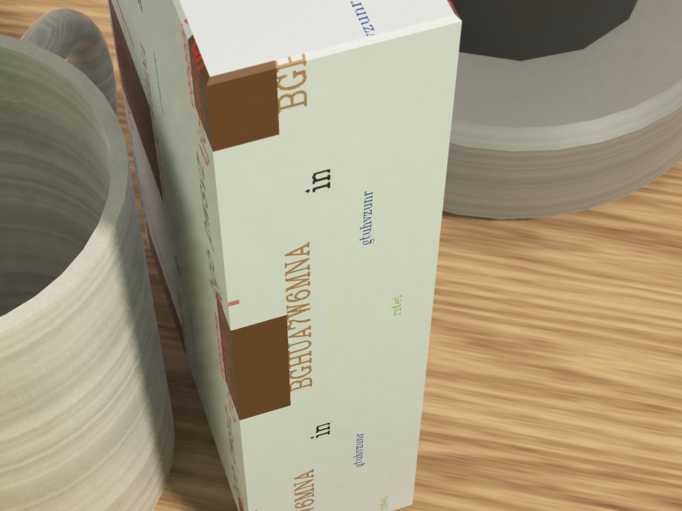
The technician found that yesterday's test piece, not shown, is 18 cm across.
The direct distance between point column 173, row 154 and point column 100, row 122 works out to 2 cm.
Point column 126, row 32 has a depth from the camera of 29 cm.
